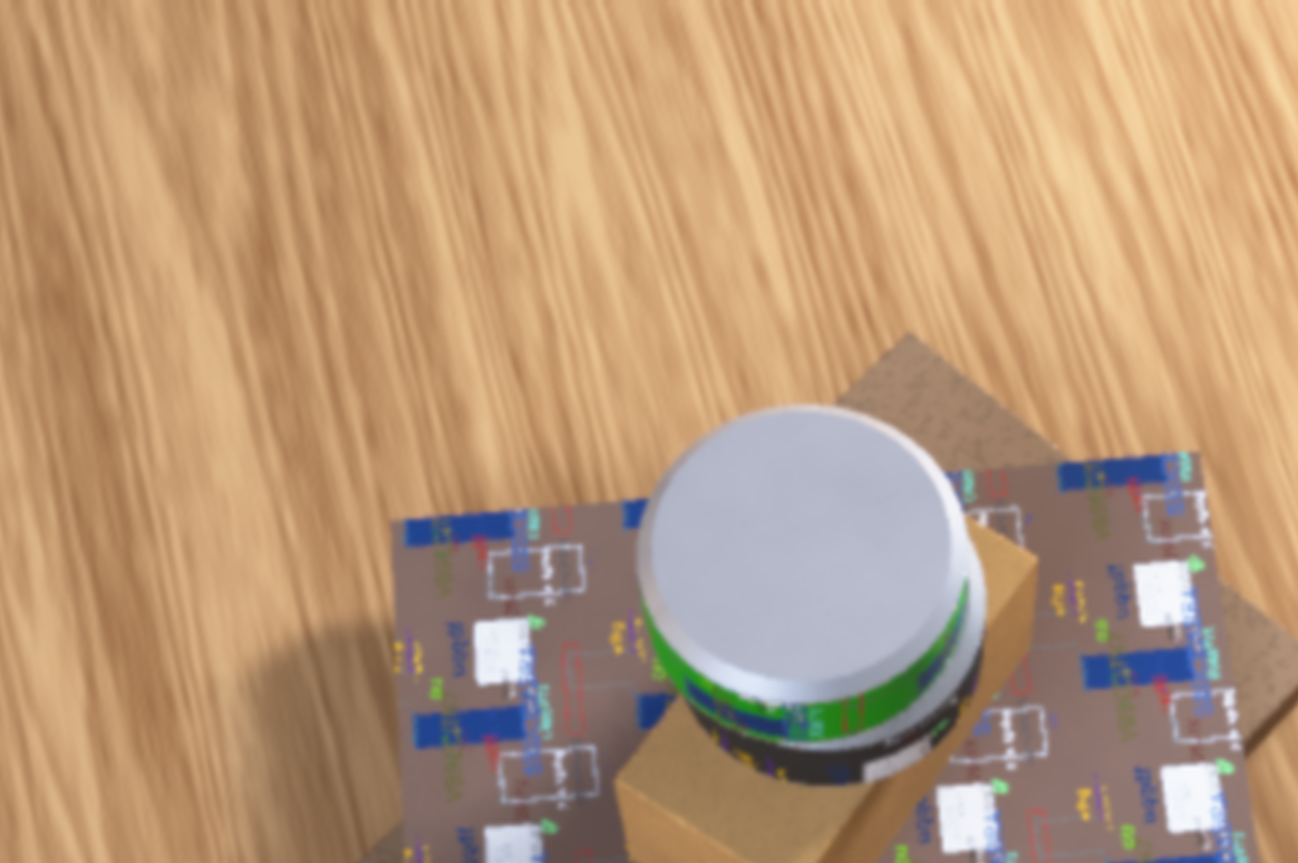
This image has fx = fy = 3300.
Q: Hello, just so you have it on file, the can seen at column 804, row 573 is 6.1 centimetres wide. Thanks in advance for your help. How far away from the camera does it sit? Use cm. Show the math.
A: Real span = 6.1 cm (as stated)
Edge pixels: (640, 573), (965, 573)
Span in pixels = 965 - 640 = 325 px
Depth = focal length * real span / span in pixels = 3300 * 6.1 / 325 = 61.9 cm
